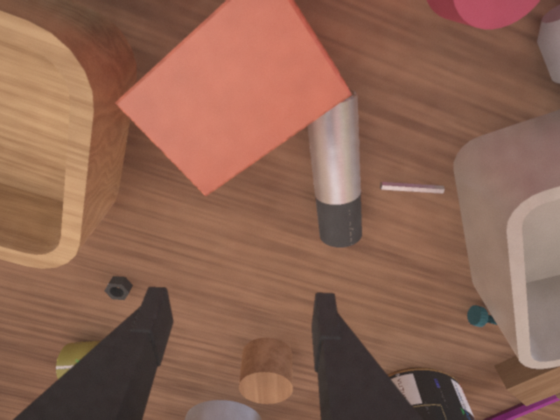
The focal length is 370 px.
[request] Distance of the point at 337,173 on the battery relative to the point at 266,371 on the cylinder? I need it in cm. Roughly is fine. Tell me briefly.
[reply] roughly 13 cm
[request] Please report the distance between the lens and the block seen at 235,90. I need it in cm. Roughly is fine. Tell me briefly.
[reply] Approximately 12 cm.
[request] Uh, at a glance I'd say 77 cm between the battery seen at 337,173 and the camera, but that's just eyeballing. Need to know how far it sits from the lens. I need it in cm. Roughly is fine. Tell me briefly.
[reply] I'd estimate 16 cm.
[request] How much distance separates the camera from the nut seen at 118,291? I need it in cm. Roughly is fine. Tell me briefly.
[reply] That's 22 cm.
